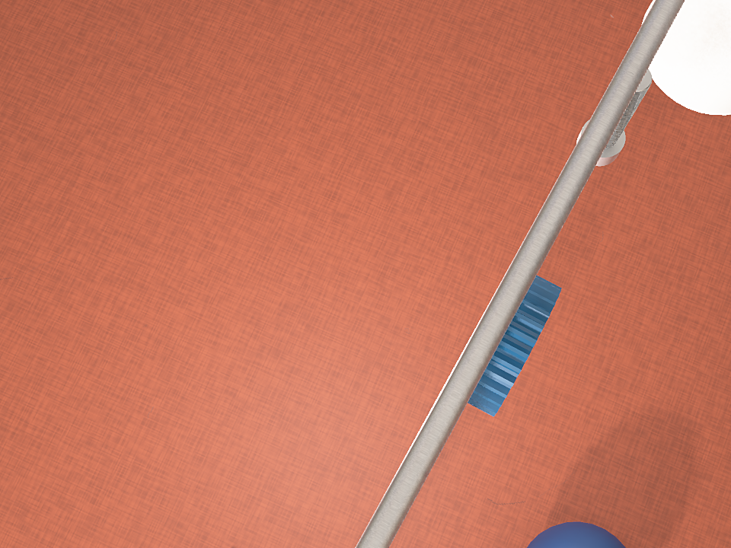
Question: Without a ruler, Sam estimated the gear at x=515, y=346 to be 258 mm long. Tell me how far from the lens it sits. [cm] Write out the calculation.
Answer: Physical size ≈ 4.8 cm
Edge pixels: (481, 409), (550, 282)
Apparent size = √((550 - 481)² + (409 - 282)²) = 145 px
Focal length ≈ 1160 px
Distance from the camera = focal length · physical size / apparent size = 1160 · 4.8 / 145 = 38.4 cm
